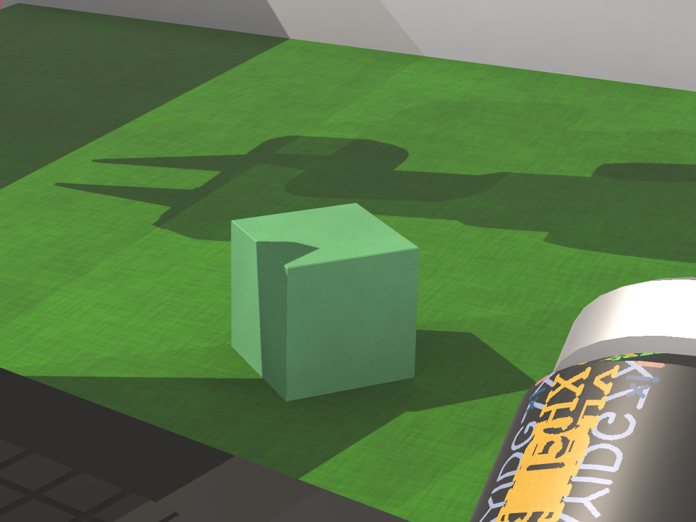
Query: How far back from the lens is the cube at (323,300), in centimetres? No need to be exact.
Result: 56 cm
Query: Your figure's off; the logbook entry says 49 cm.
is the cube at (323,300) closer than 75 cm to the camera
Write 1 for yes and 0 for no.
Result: 1
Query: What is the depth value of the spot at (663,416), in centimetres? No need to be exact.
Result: 23 cm
